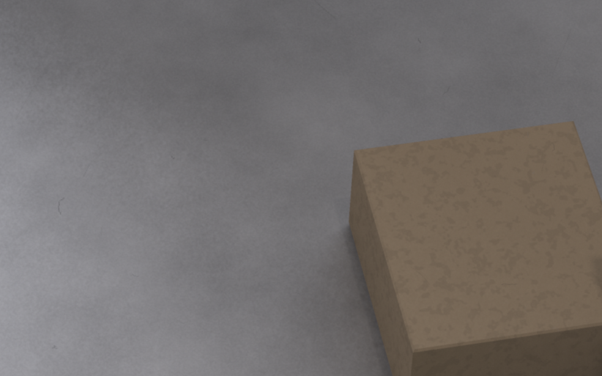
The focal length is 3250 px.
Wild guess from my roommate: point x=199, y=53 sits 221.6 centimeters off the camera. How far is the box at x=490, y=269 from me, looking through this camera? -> The range from the camera to the box at x=490, y=269 is 117.4 centimeters.
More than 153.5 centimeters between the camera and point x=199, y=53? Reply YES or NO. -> NO
